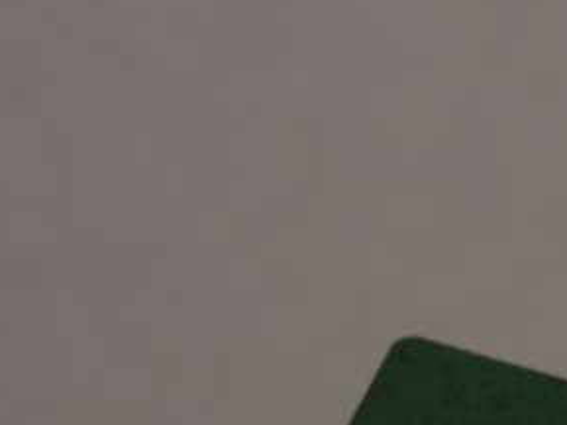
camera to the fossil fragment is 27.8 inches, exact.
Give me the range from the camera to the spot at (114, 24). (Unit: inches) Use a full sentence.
The camera sees the spot at (114, 24) at a depth of 15.1 inches.
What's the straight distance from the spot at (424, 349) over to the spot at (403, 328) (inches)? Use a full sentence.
From the spot at (424, 349) to the spot at (403, 328) it is 2.1 inches.
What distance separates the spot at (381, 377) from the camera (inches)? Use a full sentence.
The camera sees the spot at (381, 377) at a depth of 10.7 inches.
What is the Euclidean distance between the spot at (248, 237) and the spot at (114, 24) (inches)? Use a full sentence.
Taking depth into account, the spot at (248, 237) and the spot at (114, 24) are 2.3 inches apart.
